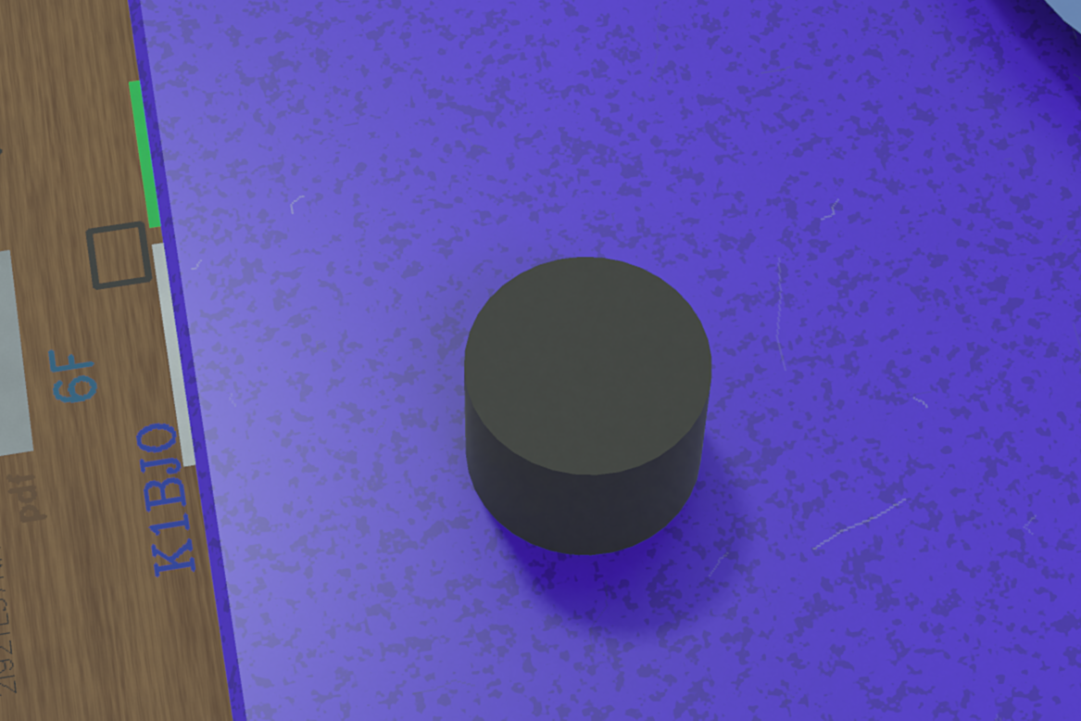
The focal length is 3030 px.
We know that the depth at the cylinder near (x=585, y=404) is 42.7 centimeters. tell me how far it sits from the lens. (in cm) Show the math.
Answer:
Distance from the camera ≈ 42.7 cm (your figure)
So the depth is 42.7 cm.
